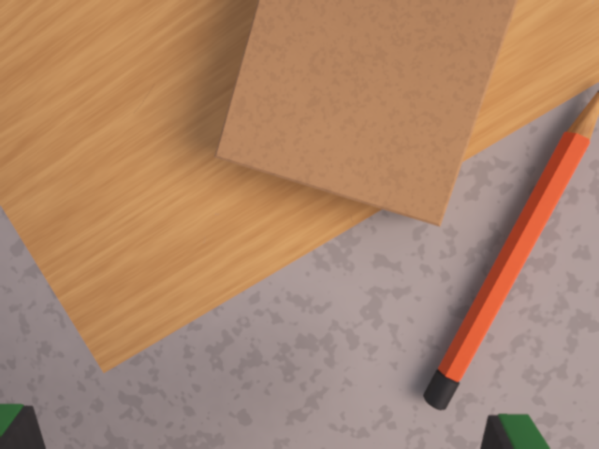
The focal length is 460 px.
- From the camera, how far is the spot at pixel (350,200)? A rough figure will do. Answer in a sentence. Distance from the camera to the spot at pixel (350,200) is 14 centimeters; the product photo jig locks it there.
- The z-distance from the camera to the spot at pixel (350,200) is 14 centimeters.
